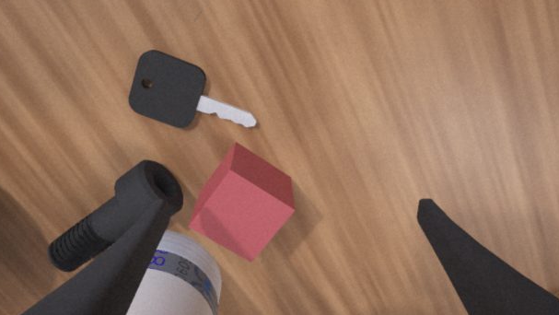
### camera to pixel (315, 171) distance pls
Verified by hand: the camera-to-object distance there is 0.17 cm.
0.17 cm can't be right. It looks like about 0.174 m.

